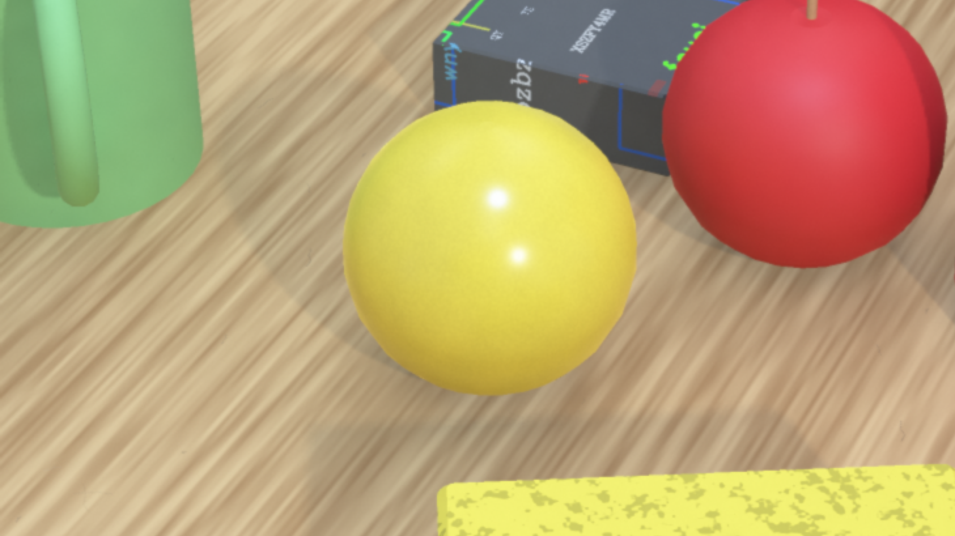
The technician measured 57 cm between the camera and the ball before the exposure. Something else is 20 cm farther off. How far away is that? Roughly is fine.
77 cm.
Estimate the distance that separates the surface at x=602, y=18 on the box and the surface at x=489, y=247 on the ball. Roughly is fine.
About 14 cm.
